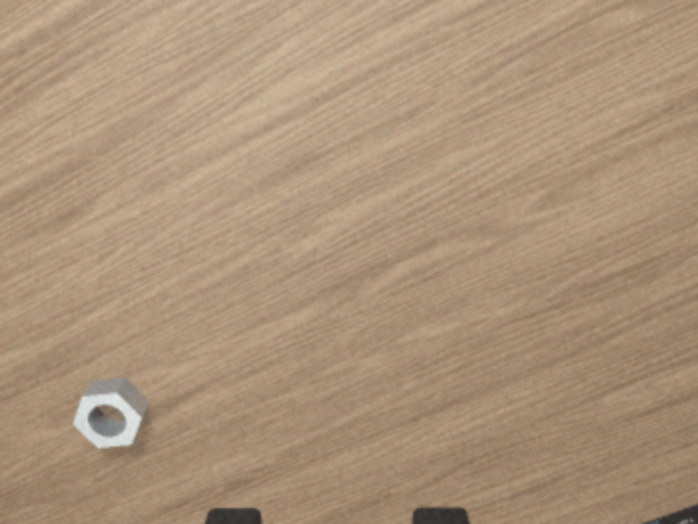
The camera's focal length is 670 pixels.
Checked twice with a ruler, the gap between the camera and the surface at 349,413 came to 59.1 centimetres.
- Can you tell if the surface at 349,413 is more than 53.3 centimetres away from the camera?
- Yes.
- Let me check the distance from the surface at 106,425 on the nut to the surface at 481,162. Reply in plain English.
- I get 38.5 centimetres.
